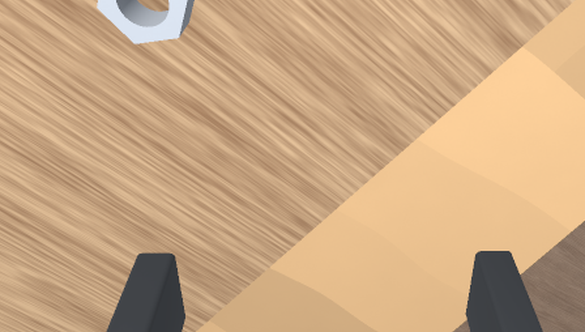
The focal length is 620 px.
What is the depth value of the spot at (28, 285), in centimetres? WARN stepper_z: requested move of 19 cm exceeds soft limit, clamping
~29.7 centimetres
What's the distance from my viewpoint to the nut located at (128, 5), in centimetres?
~20.7 centimetres
